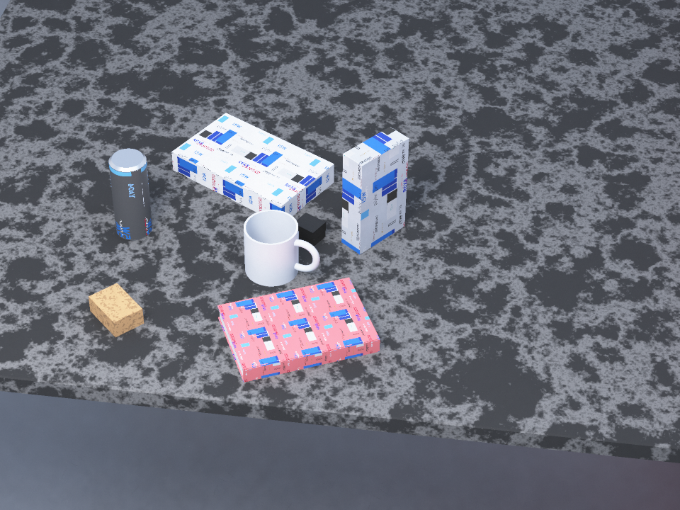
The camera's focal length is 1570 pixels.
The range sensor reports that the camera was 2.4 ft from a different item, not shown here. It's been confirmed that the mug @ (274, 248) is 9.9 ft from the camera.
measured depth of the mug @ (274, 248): 9.9 ft
